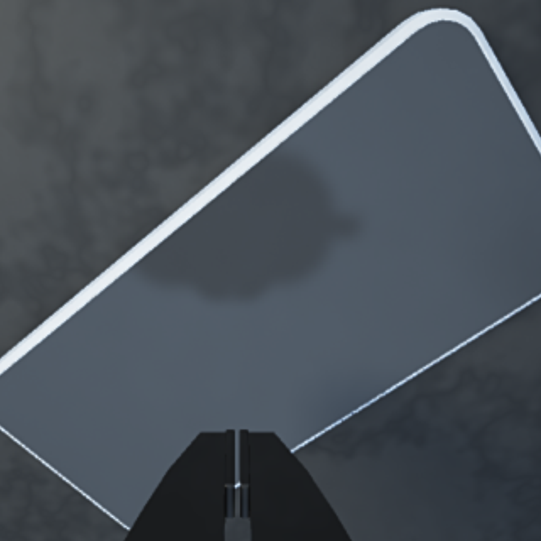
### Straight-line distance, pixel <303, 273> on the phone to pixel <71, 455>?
8.8 centimetres

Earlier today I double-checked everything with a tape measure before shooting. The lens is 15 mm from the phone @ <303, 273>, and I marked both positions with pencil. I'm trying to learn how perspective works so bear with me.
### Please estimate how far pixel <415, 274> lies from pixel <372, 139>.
3.6 centimetres

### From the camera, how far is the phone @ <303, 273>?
About 14.8 centimetres, going by the photo. Is 15 mm a typo?

